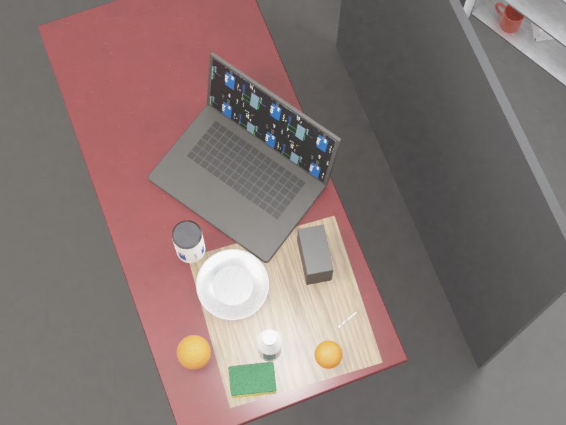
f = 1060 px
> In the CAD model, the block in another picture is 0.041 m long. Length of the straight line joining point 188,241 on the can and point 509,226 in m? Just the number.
0.71
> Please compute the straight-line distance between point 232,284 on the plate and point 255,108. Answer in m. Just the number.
0.4
